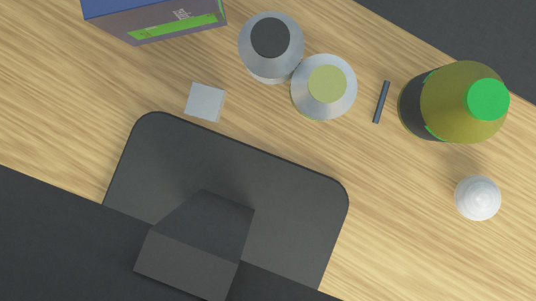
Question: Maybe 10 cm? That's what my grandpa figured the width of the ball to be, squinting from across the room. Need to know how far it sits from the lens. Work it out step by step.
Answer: Physical size ~ 4.1 cm
Opposite edges: (454, 197), (500, 197)
Size in the image = 500 - 454 = 46 px
Focal length ~ 720 px
Depth = focal length * physical size / size in the image = 720 * 4.1 / 46 = 64.2 cm
